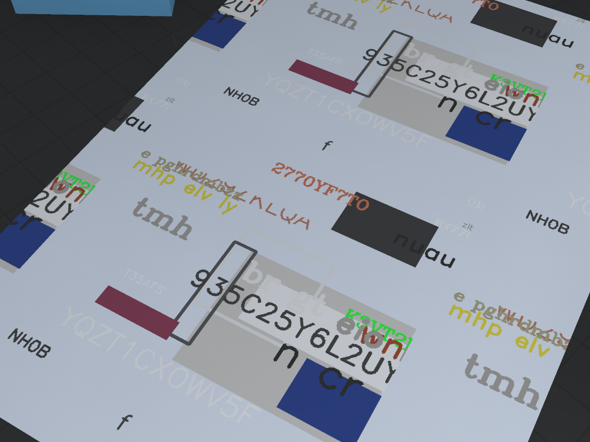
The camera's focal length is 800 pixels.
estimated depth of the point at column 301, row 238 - 31.3 cm
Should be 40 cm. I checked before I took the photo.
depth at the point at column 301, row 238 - 40 cm
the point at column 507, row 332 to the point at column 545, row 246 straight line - 5.5 cm
